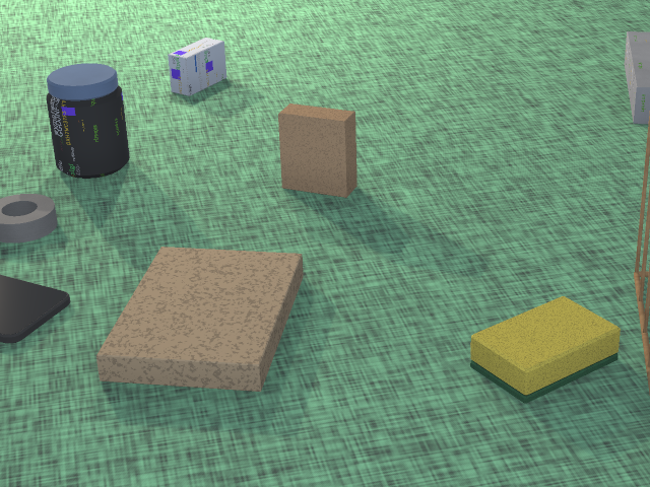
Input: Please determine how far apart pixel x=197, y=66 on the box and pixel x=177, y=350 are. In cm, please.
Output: Close to 58.8cm.
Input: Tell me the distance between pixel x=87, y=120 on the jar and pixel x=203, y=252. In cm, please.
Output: The distance is about 24cm.
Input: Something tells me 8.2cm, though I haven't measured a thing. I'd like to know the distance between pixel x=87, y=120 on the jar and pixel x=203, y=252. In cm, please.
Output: About 24cm.
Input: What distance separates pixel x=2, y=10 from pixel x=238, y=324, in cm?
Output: Somewhere around 96.8cm.
